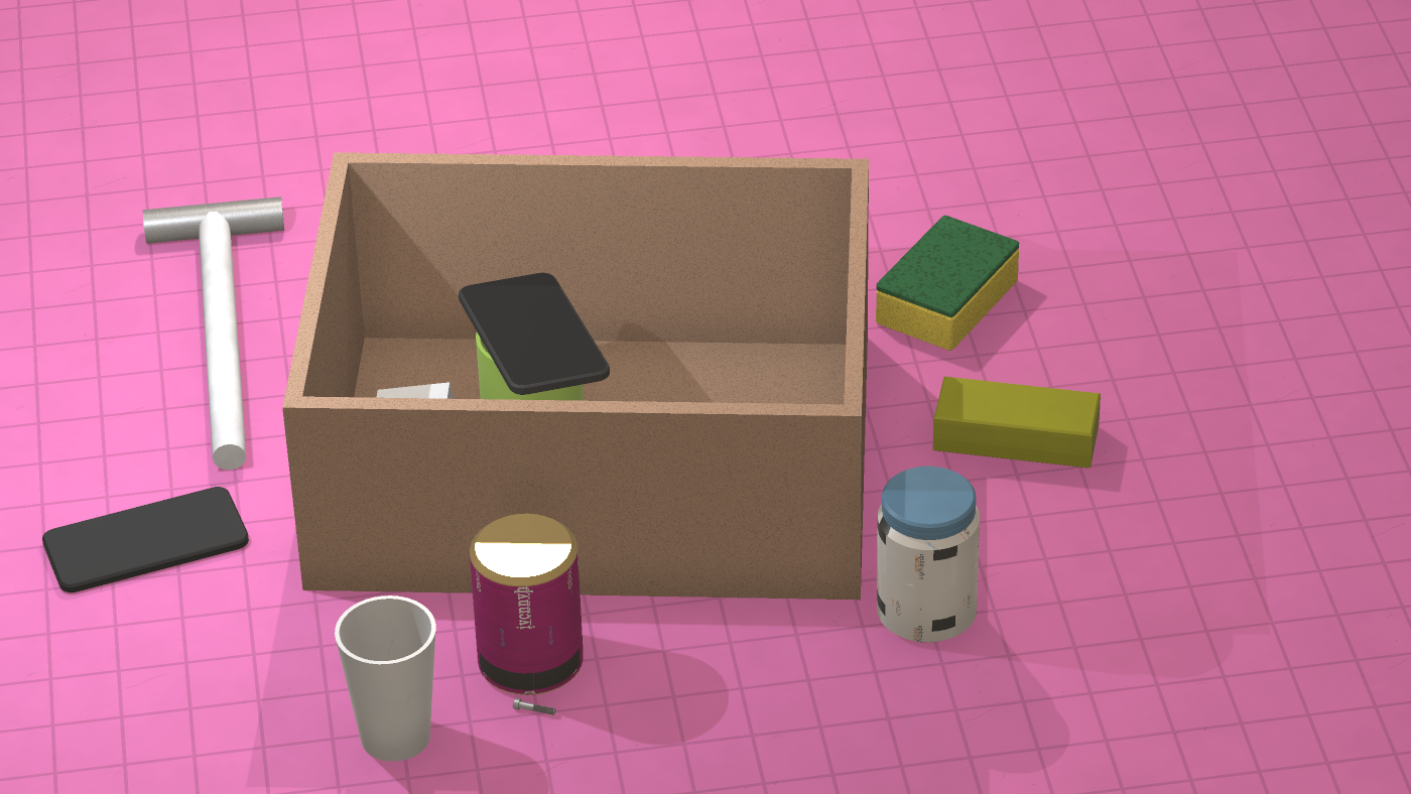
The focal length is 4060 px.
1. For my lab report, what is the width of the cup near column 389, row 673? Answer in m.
0.06 m.
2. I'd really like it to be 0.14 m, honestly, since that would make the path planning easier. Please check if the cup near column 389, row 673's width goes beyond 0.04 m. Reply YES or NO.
YES.
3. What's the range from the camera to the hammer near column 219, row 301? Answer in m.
3.14 m.
